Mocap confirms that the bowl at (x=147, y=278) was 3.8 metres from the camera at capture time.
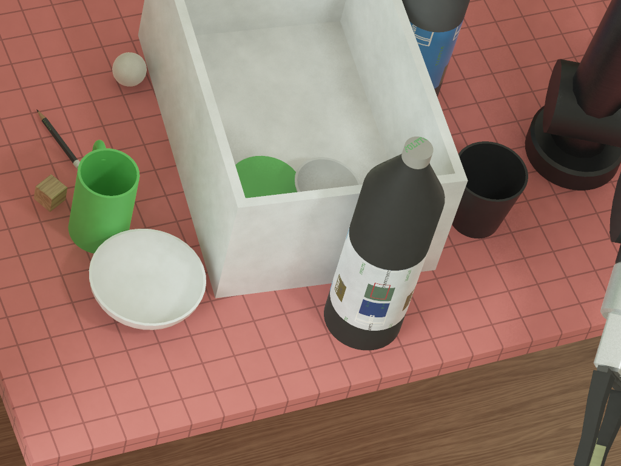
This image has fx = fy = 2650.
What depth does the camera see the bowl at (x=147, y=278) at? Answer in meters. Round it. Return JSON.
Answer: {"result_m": 3.8}
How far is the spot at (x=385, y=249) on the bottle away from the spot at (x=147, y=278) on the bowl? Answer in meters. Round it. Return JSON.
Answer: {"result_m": 0.4}
